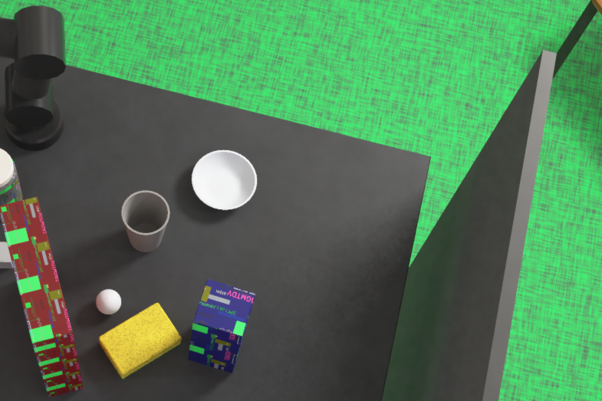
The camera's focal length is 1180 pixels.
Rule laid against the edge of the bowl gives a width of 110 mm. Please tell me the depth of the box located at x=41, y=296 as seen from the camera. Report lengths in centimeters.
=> Approx. 162 cm.
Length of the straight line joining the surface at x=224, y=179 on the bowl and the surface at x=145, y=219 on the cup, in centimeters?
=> Approx. 16 cm.
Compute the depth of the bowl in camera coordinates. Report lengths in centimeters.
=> Approx. 203 cm.
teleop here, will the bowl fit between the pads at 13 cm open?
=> Yes.
